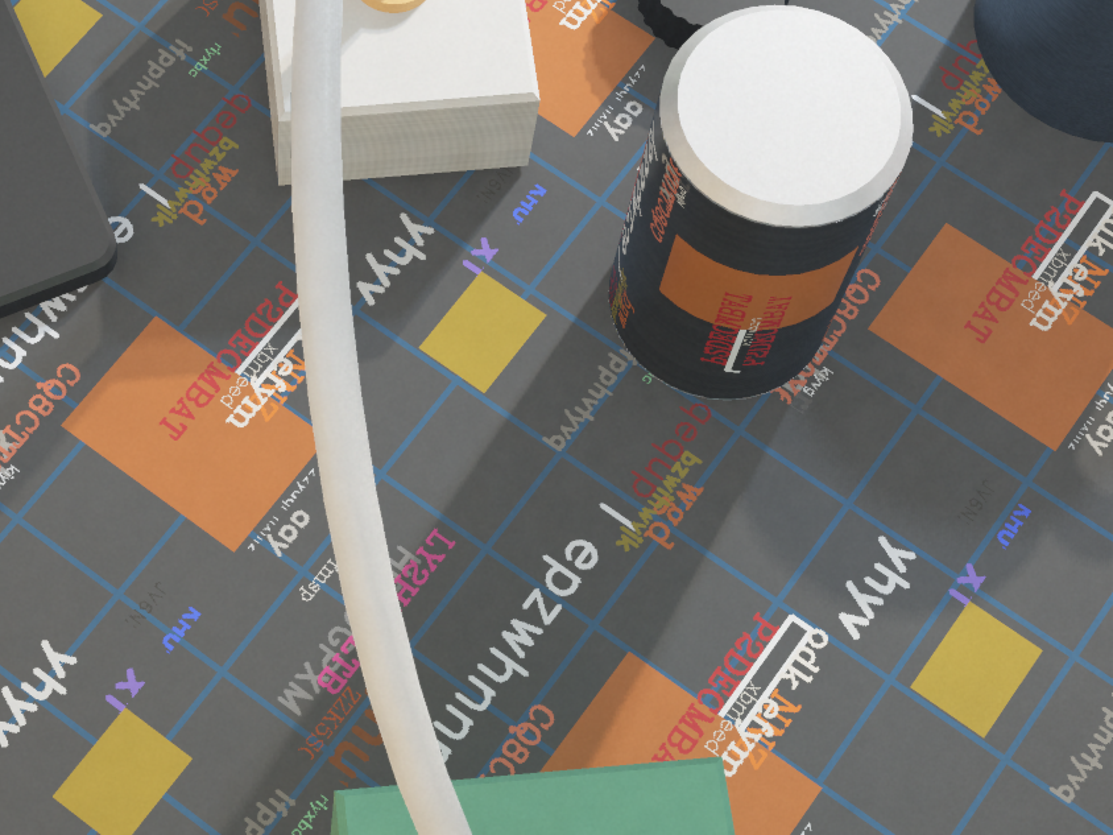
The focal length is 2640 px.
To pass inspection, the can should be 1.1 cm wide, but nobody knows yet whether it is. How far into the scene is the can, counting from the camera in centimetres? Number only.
67.5
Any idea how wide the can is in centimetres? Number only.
6.4
